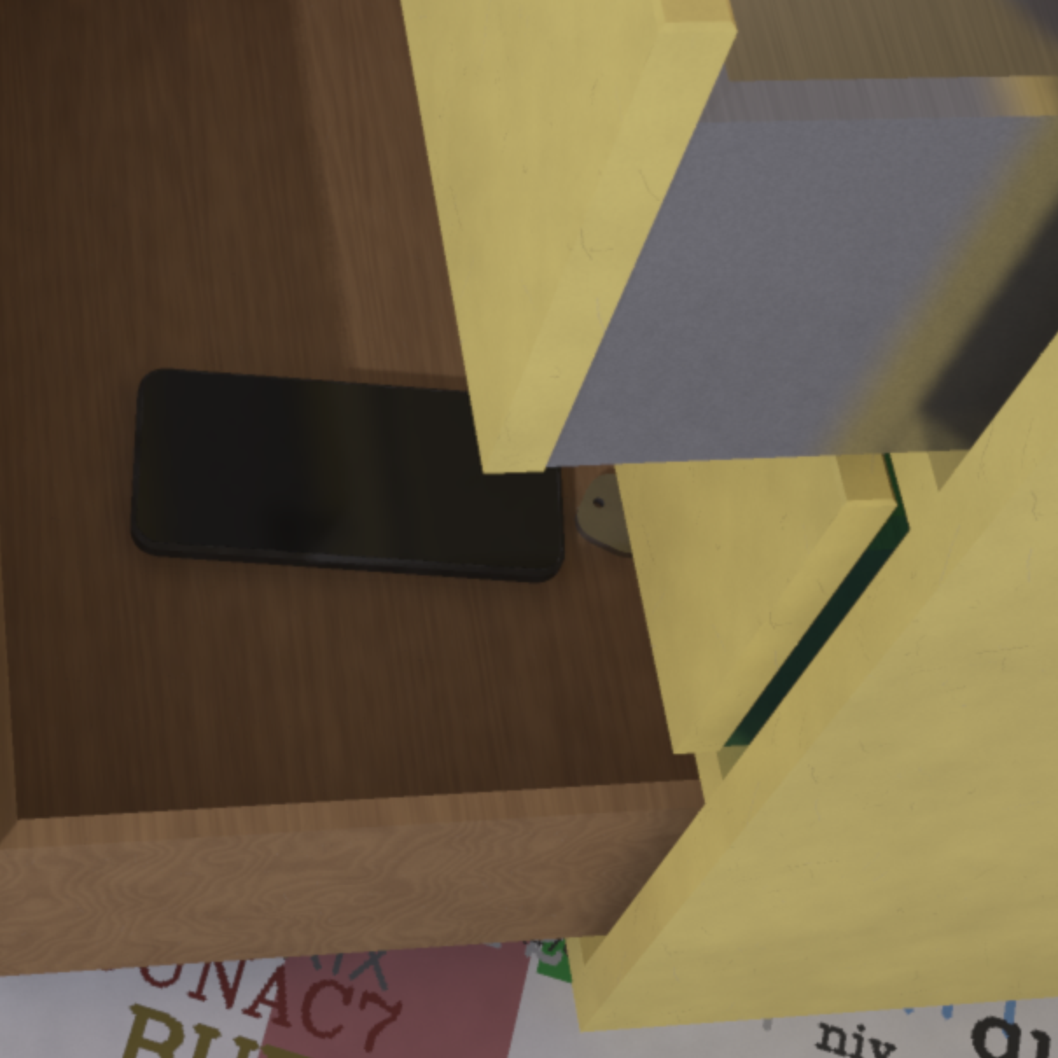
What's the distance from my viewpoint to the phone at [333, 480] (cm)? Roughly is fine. 80 centimeters
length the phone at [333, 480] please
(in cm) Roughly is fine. 15 centimeters
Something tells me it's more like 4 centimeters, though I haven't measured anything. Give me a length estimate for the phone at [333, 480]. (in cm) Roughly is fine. 15 centimeters
